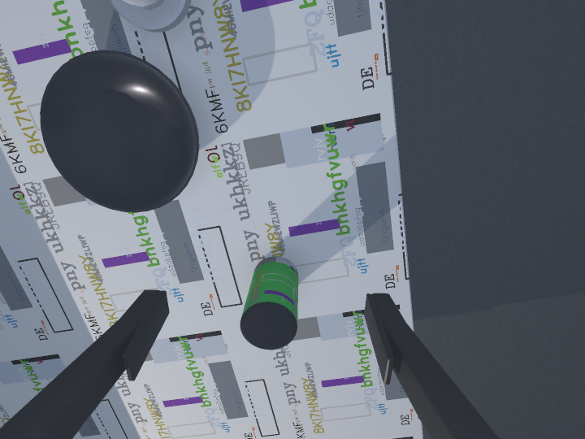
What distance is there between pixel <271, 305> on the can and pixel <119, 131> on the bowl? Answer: 11.4 inches
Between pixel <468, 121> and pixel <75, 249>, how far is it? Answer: 53.1 inches
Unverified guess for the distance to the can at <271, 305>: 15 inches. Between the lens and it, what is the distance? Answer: 14.9 inches
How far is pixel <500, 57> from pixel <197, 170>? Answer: 50.5 inches
